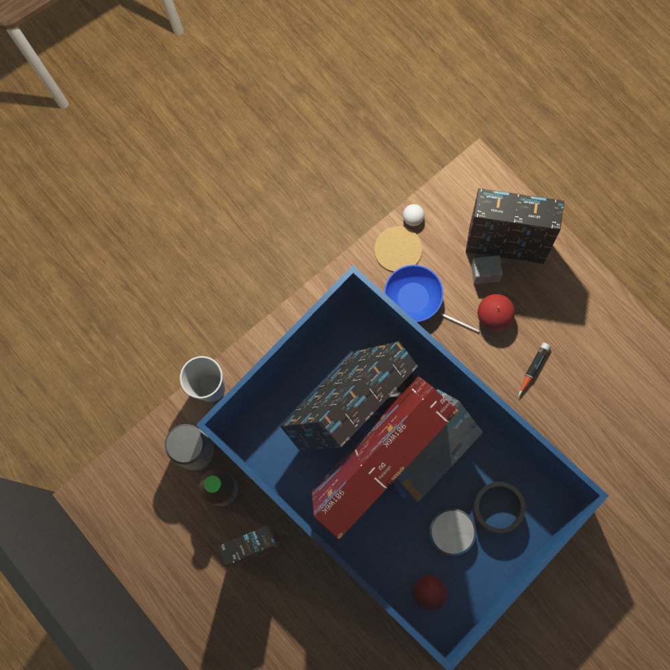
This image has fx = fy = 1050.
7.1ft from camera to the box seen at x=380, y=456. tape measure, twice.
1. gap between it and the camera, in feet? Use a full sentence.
Relative to the camera, the box seen at x=380, y=456 sits at a depth of 7.1ft.
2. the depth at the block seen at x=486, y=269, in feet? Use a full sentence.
The distance from the camera to the block seen at x=486, y=269 is 8.6ft.
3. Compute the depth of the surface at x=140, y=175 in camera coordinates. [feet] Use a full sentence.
The camera is separated from the surface at x=140, y=175 by 12.2ft.
